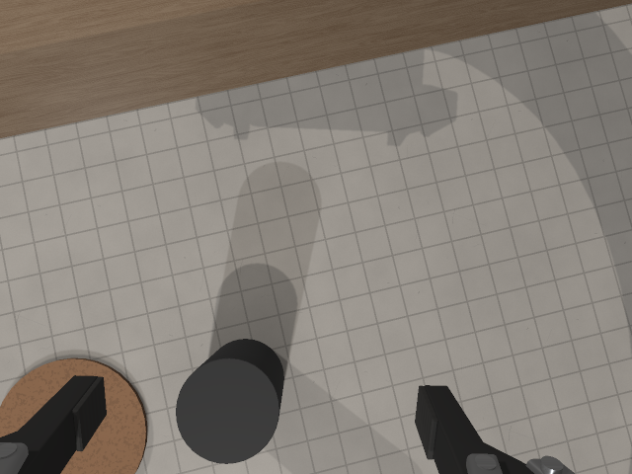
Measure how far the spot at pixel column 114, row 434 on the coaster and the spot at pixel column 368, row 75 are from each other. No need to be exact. around 31 cm
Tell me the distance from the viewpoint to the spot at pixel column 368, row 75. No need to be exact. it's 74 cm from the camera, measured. 74 cm
